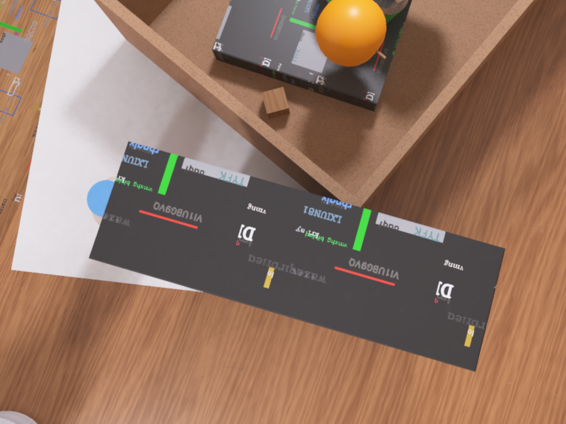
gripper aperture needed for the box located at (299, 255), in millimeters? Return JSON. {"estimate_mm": 63}
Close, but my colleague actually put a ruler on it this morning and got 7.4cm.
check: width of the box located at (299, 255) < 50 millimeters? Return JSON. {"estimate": false}
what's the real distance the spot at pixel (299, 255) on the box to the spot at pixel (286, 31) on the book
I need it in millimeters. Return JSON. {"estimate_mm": 425}
